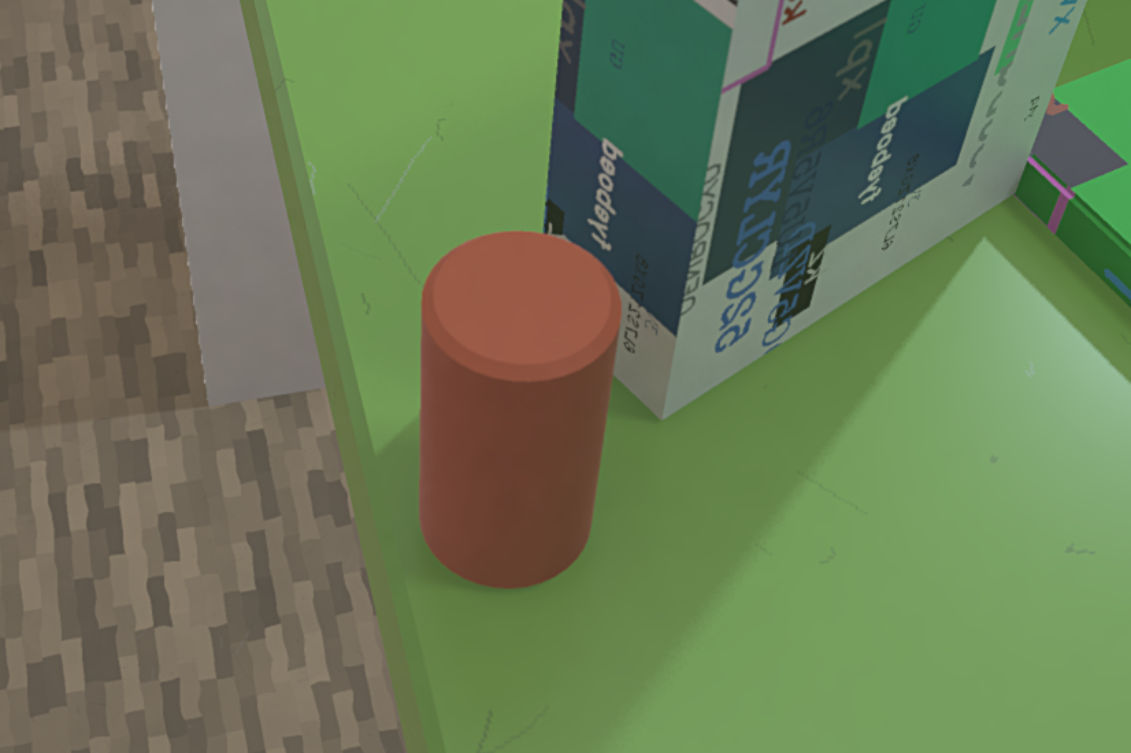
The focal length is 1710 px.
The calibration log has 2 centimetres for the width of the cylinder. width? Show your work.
Real size = 2.0 cm, as given
Answer: 2.0 cm
